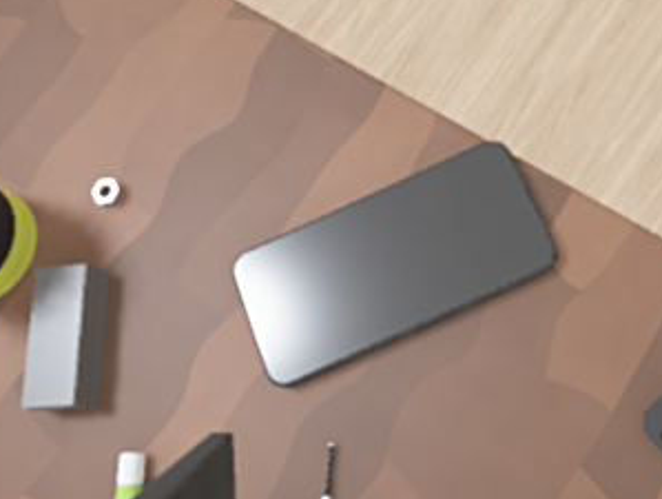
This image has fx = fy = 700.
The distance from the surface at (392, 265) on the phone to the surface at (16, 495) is 0.221 meters.
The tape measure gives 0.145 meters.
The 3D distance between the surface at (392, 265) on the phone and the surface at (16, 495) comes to 0.145 meters.
